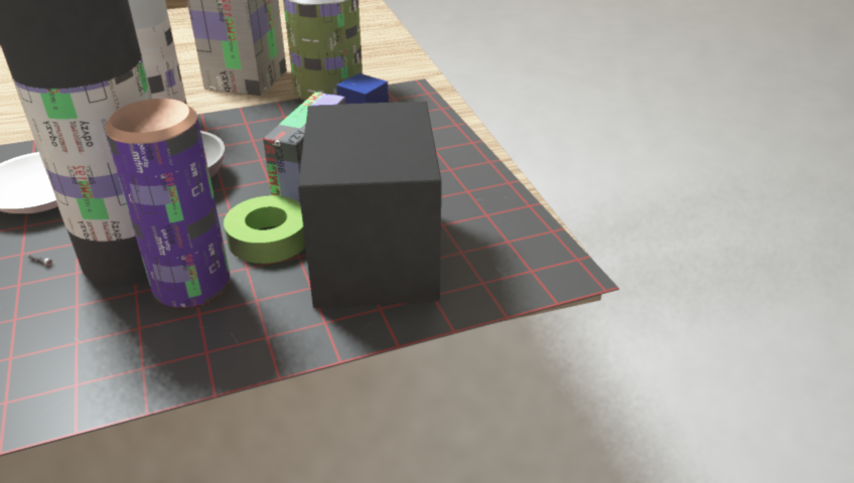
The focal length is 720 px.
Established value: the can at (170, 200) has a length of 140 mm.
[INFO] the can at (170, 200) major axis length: 140 mm
